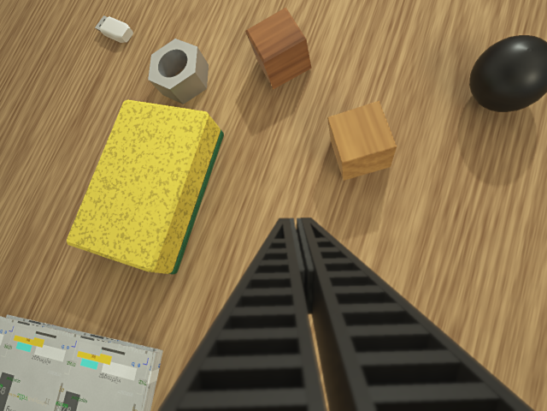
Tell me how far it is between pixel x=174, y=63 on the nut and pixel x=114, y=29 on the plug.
76 millimetres
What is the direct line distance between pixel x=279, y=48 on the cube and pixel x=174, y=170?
104 millimetres
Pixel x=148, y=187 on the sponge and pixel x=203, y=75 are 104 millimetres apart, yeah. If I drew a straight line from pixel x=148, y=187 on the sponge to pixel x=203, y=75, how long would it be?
104 millimetres
